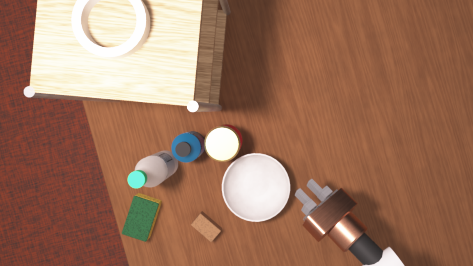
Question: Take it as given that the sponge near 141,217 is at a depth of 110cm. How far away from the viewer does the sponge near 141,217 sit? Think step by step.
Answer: Depth ≈ 110.0 cm (your figure)
No estimate is needed, so the answer is 110.0 cm.
